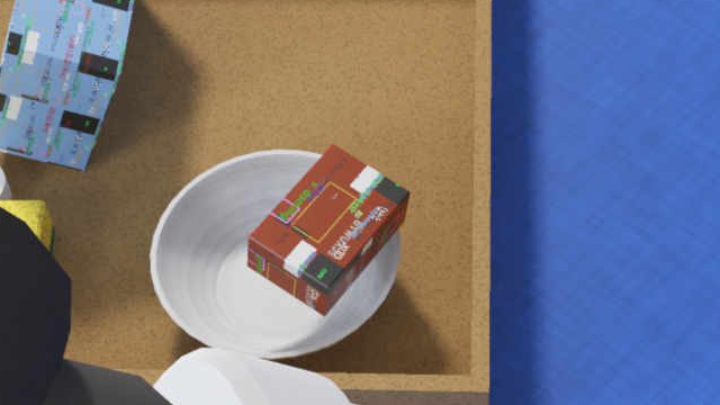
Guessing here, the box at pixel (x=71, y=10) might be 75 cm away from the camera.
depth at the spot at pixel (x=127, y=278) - 88.6 cm
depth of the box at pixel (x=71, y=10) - 86.9 cm
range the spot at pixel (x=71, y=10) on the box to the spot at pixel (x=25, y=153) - 10.1 cm
